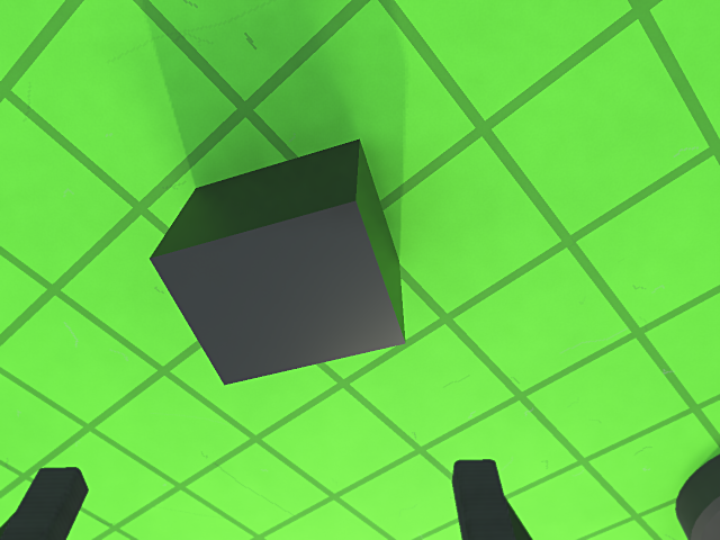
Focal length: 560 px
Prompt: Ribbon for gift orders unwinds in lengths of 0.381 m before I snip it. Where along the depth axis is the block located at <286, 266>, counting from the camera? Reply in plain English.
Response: It's about 0.162 m away.

